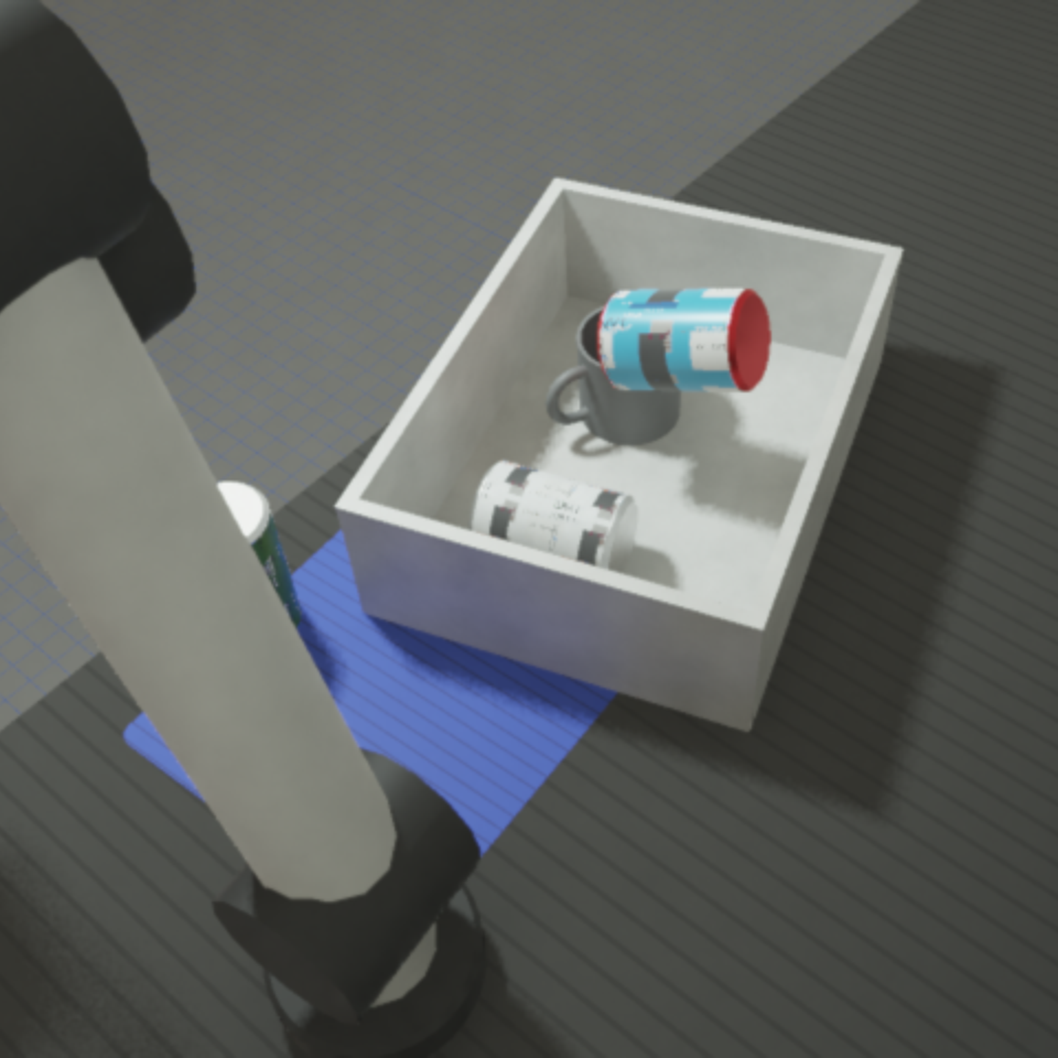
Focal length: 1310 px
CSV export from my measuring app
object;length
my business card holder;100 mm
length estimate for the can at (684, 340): 125 mm
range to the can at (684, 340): 928 mm
